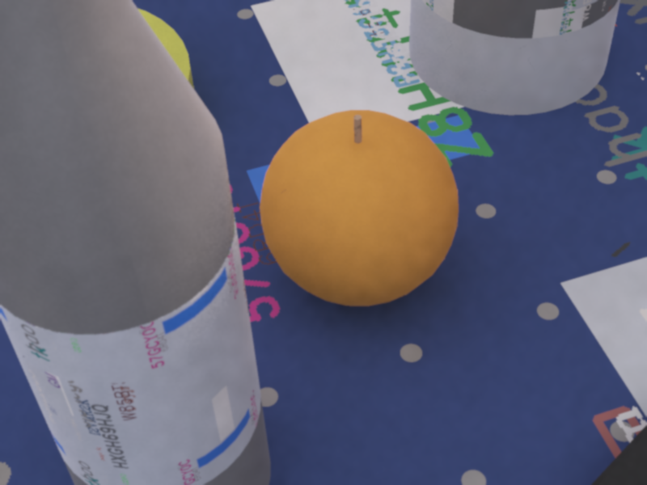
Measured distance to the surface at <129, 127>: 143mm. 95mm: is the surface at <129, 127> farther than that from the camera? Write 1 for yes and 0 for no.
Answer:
1
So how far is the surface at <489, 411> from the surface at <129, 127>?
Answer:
about 133mm
